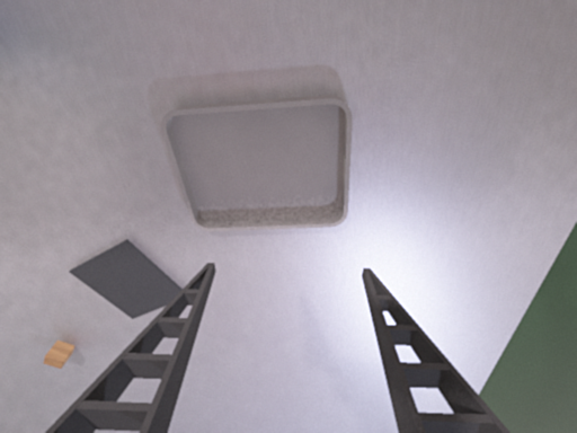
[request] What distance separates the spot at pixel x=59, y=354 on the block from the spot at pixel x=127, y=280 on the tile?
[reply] 21 cm
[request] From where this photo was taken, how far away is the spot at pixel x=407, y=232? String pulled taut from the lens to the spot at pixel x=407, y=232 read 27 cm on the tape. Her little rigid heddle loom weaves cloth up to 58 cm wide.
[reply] 27 cm
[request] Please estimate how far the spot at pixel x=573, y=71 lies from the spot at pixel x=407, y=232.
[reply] 16 cm
